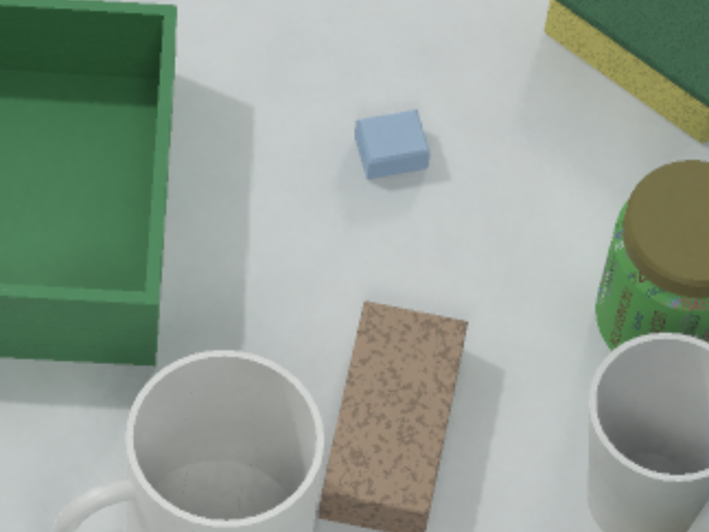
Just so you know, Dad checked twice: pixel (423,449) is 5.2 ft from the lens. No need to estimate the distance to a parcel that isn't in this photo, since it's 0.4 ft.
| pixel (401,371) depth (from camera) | 5.3 ft |
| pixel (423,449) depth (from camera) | 5.2 ft |
